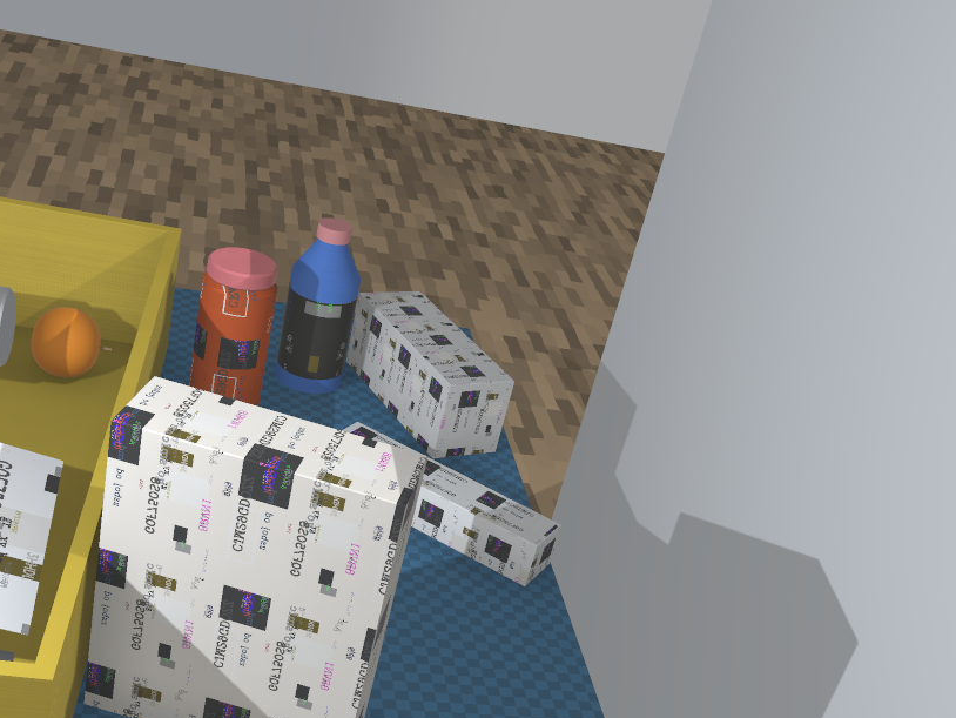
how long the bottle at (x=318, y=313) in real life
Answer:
approx. 16.4 centimetres
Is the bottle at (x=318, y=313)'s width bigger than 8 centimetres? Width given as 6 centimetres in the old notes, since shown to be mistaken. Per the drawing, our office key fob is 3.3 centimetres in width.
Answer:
nope
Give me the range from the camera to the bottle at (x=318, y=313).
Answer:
approx. 112.9 centimetres
